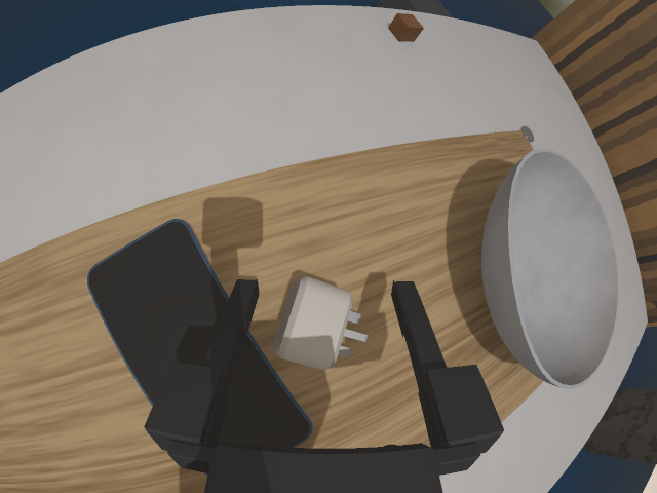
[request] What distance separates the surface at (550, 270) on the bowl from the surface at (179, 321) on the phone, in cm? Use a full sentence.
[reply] The straight-line distance between the surface at (550, 270) on the bowl and the surface at (179, 321) on the phone is 32.4 centimeters.
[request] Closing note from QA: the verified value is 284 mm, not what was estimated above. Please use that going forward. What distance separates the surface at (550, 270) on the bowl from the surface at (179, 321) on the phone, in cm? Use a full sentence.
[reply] Measured in 3D, the distance from the surface at (550, 270) on the bowl to the surface at (179, 321) on the phone is 28.4 centimeters.
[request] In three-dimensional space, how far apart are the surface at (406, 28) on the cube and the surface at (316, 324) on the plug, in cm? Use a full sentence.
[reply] The segment joining the surface at (406, 28) on the cube and the surface at (316, 324) on the plug has a length of 25.5 centimeters.
